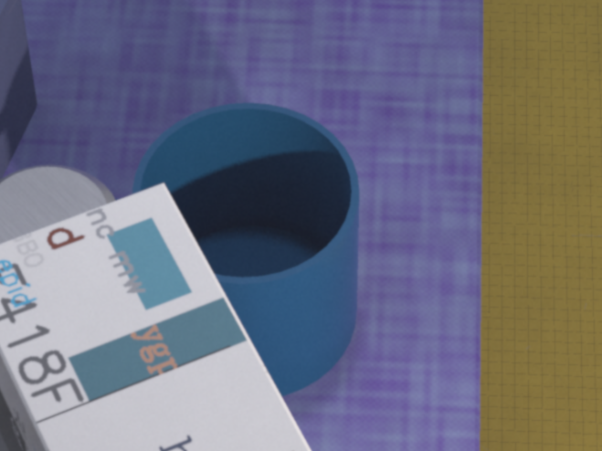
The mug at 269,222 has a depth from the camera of 97.2 cm.
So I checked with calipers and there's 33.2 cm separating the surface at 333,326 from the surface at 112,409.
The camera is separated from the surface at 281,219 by 96.7 cm.
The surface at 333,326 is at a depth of 91.4 cm.
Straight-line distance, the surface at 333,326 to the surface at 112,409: 33.2 cm.
